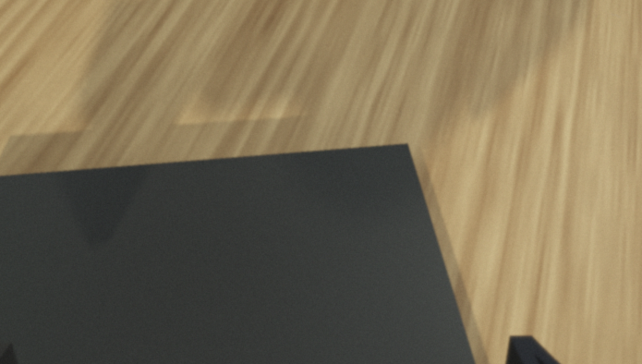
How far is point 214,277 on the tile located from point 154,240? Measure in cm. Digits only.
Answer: 1.7
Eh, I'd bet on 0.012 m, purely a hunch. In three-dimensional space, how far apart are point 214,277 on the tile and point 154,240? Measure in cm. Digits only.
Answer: 1.7
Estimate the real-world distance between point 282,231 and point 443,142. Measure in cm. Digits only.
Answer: 6
